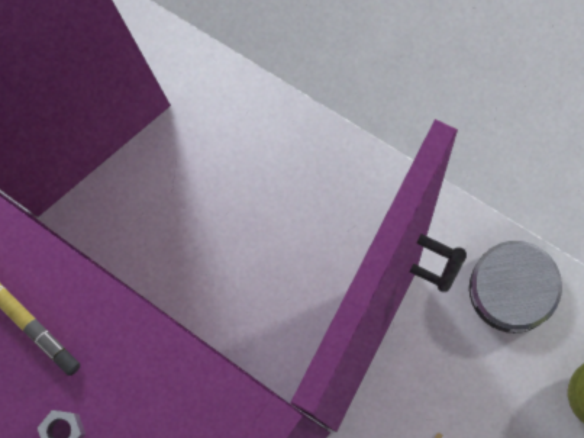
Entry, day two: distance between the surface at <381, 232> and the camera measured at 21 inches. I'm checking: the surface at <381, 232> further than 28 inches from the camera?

no

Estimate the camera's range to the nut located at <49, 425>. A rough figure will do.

20 inches

